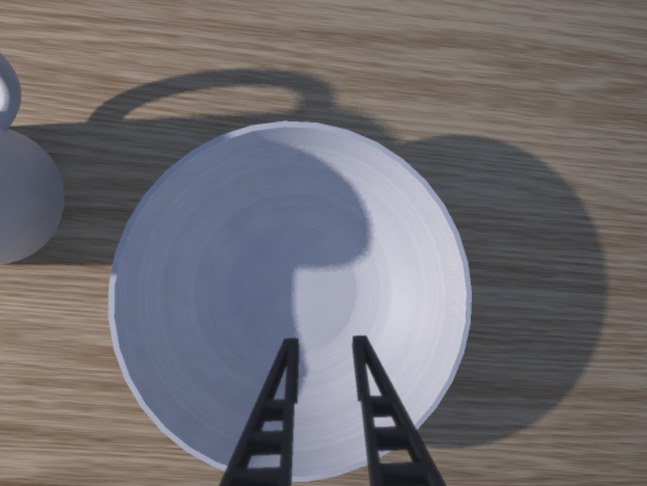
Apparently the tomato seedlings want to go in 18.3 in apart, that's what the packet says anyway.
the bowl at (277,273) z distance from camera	11.1 in.
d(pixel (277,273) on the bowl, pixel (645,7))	12 in.
